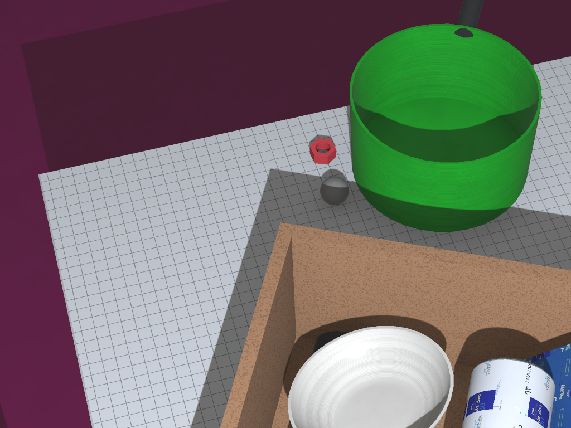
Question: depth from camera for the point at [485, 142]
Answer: The depth is 162 cm.

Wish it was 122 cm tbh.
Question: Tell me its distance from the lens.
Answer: About 162 cm.

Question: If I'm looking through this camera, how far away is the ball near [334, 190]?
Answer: 155 cm, roughly.

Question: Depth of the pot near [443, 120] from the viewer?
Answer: It's roughly 164 cm from the lens.

